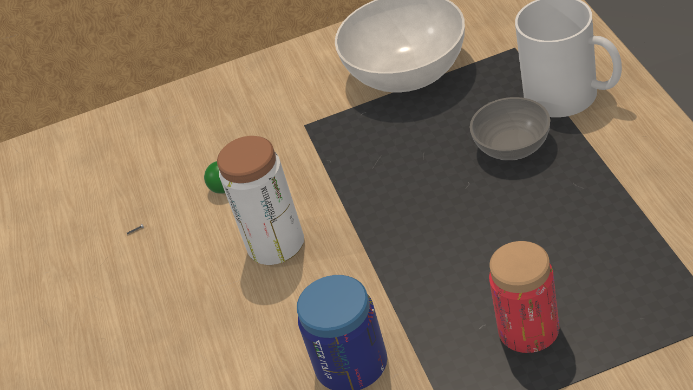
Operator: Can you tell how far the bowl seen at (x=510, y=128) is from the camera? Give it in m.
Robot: Approximately 1.416 metres
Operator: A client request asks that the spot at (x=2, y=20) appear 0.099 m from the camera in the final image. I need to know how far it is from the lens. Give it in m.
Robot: Approximately 1.633 metres
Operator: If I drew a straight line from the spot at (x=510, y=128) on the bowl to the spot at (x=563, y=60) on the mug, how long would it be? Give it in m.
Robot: Approximately 0.106 metres
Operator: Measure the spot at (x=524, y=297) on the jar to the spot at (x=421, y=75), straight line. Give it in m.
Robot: Approximately 0.412 metres
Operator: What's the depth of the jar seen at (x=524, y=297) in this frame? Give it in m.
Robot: Approximately 1.12 metres
